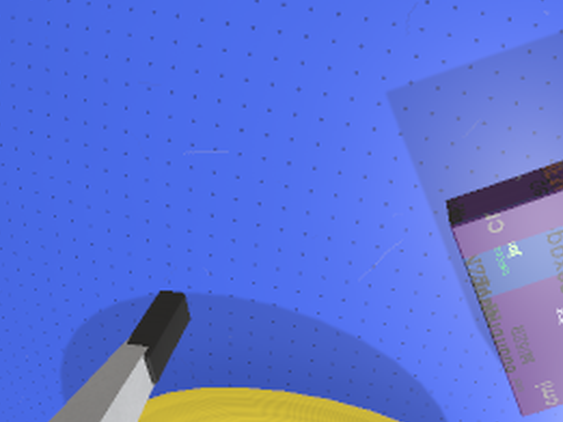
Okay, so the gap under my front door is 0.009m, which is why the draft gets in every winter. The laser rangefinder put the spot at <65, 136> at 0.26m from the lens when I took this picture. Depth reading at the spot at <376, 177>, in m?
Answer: approximately 0.236m
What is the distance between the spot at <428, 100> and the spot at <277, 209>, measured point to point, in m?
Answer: approximately 0.085m
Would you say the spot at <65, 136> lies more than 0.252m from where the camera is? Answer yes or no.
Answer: yes
